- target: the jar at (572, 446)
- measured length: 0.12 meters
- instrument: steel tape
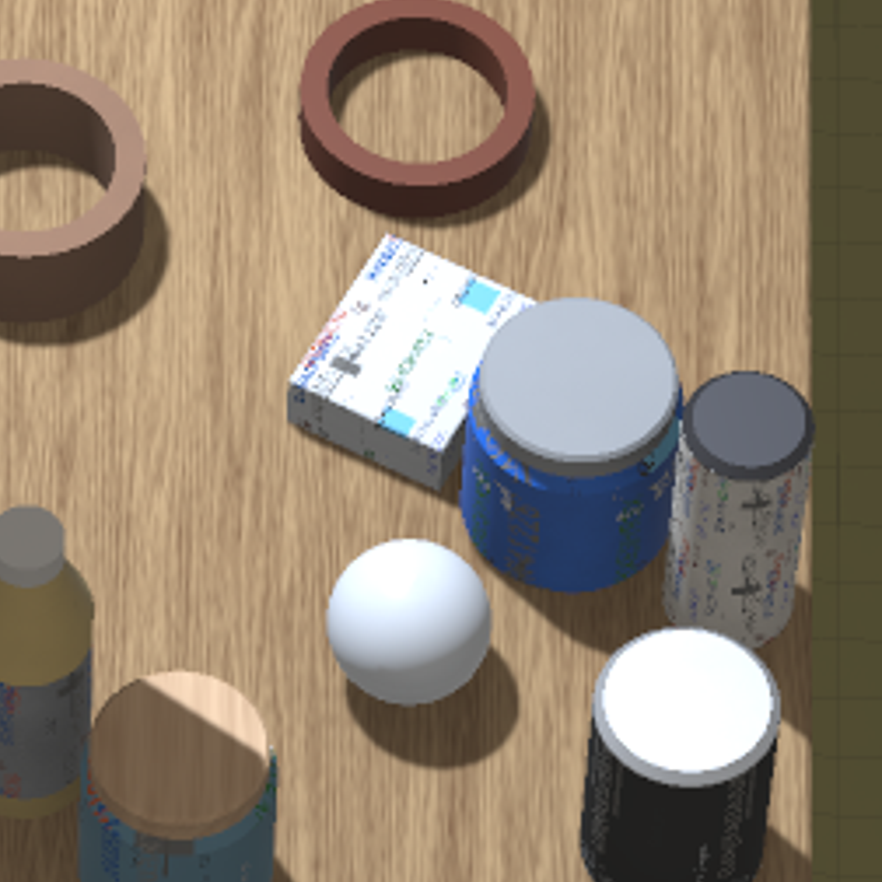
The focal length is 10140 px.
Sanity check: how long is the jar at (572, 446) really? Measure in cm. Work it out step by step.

Actual size = 12.0 cm (your figure)
There's nothing to calculate: the length is 12.0 cm.
